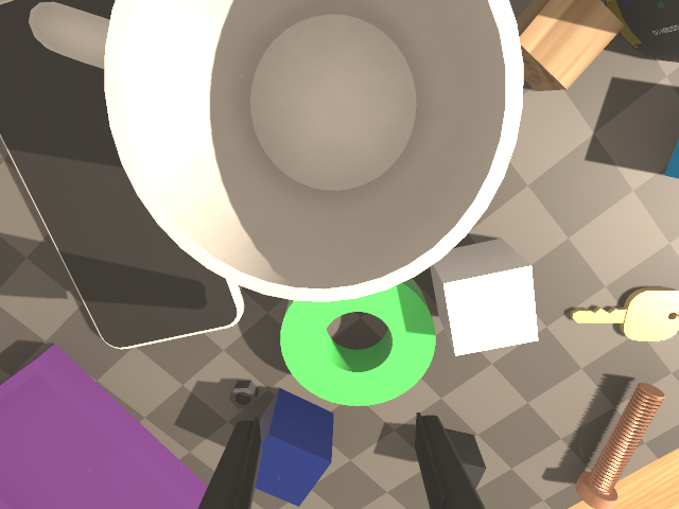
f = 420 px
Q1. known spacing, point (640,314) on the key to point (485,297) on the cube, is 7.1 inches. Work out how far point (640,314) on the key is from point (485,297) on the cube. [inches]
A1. 7.1 inches

